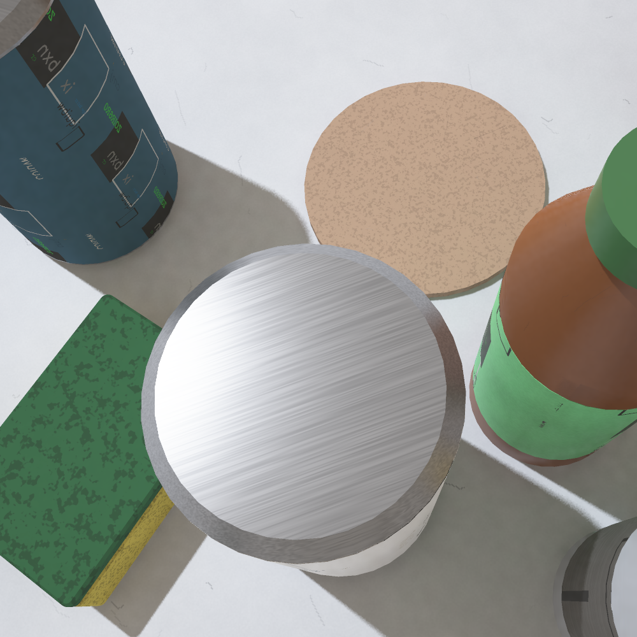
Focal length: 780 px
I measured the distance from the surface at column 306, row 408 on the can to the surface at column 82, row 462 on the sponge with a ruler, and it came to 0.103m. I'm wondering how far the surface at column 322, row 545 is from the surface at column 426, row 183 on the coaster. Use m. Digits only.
0.153
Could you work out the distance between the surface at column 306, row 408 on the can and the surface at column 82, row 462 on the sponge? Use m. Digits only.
0.103
